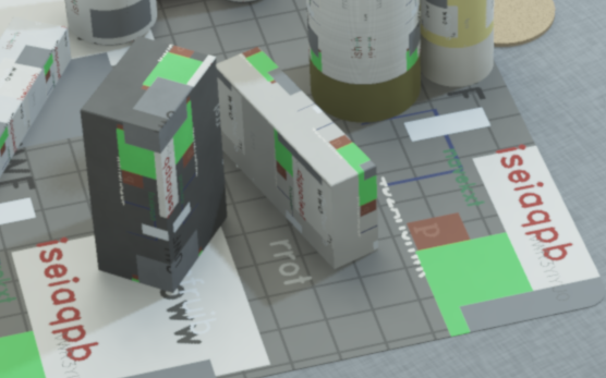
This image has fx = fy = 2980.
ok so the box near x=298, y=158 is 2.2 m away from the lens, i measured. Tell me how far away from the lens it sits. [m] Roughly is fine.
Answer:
Depth: 2.2 m.
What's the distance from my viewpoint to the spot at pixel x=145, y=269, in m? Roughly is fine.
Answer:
The depth is 2.2 m.
